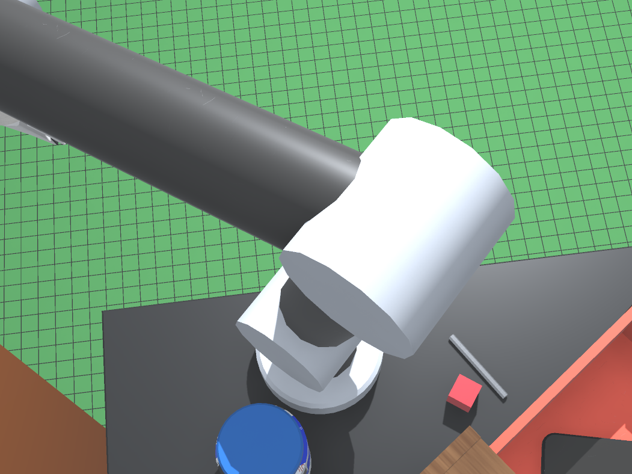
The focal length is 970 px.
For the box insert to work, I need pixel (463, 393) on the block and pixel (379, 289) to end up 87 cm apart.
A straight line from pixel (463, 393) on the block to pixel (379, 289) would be 46 cm long.
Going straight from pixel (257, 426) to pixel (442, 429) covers 21 cm.
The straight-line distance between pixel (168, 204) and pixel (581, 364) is 129 cm.
